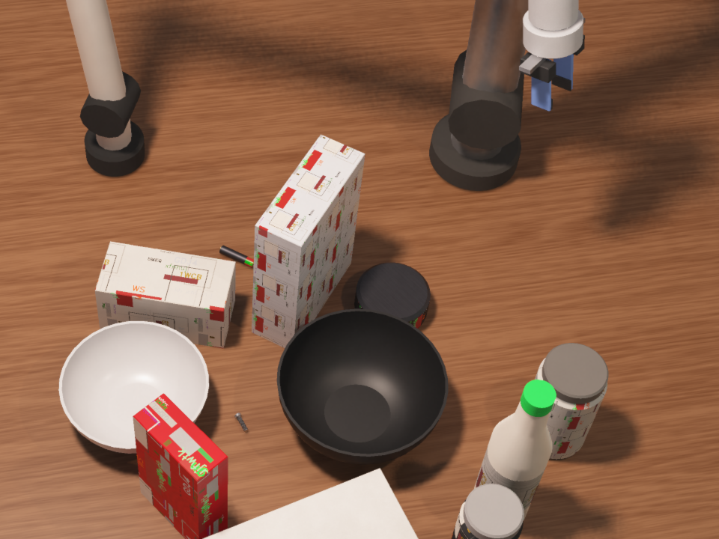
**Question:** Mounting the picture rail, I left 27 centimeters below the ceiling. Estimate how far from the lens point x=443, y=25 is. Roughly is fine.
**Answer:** Approximately 186 centimeters.

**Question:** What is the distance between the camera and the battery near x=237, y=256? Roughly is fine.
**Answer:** Approximately 159 centimeters.

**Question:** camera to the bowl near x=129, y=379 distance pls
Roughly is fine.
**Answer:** Approximately 149 centimeters.

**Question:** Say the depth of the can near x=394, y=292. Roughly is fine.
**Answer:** Approximately 155 centimeters.

